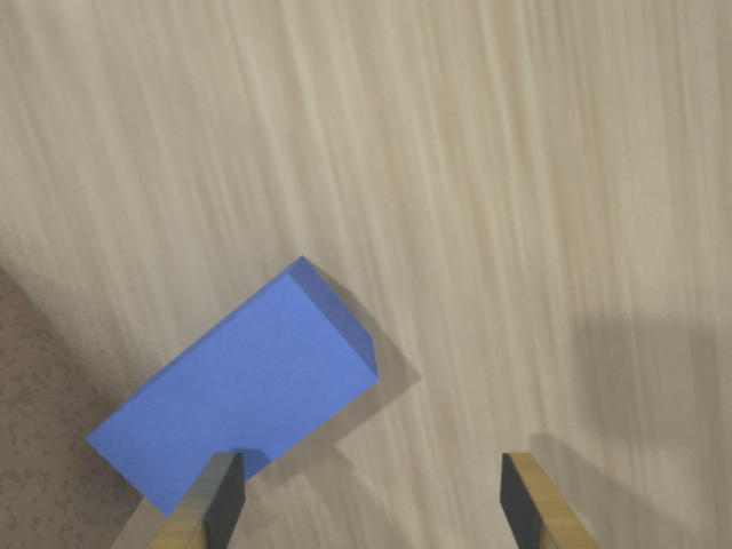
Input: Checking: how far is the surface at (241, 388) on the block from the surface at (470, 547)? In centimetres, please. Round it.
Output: 11 centimetres
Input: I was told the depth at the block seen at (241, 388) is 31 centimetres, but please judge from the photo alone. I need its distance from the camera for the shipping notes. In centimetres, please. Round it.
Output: 12 centimetres
